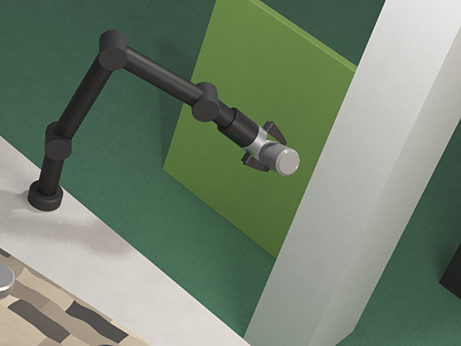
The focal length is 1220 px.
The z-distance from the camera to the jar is 8.7 feet.
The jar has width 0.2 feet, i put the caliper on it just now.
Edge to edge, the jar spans 0.2 feet.
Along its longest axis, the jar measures 0.3 feet.
